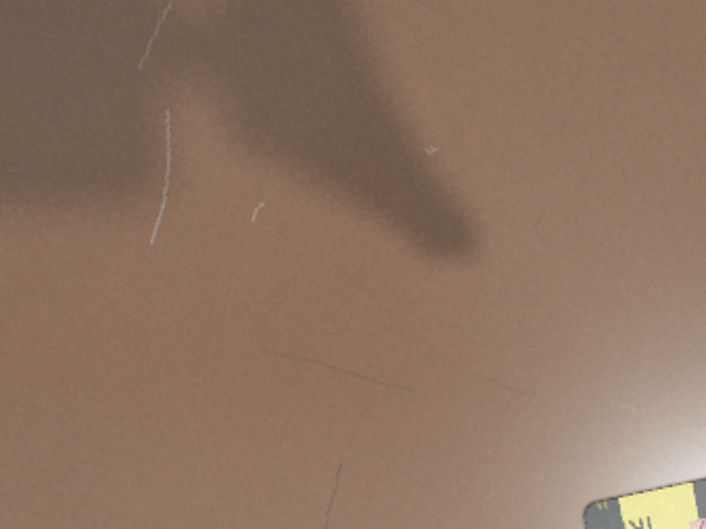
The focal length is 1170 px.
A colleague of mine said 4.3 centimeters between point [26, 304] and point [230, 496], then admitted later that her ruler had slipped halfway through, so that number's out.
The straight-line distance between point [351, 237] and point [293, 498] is 5.6 centimeters.
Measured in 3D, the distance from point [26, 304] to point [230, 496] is 5.8 centimeters.
